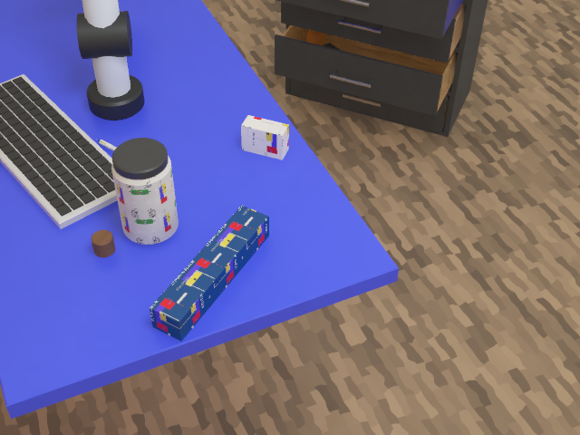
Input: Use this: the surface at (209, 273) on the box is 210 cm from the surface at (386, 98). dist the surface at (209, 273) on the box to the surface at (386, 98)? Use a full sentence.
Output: The direct distance between the surface at (209, 273) on the box and the surface at (386, 98) works out to 210 cm.
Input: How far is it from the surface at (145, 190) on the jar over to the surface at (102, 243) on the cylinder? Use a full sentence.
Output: A string stretched from the surface at (145, 190) on the jar to the surface at (102, 243) on the cylinder would measure 13.5 cm.
